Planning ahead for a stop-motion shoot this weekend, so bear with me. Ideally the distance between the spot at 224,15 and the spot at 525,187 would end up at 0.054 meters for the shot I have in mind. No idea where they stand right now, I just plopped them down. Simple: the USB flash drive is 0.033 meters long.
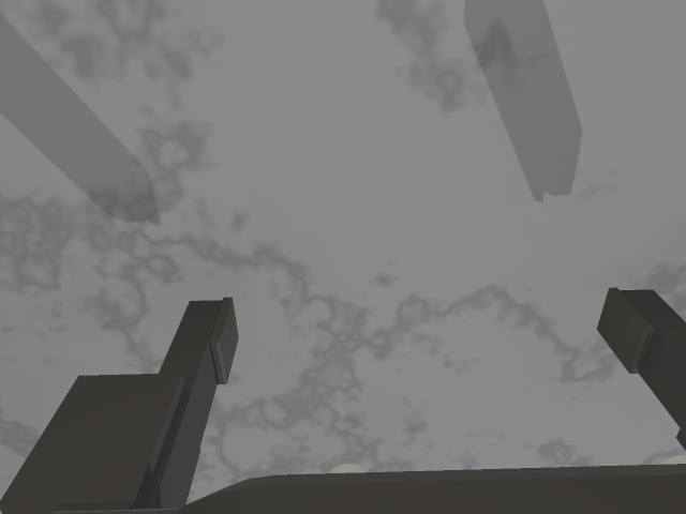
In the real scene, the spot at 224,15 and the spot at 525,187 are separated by 0.07 meters, point to point.
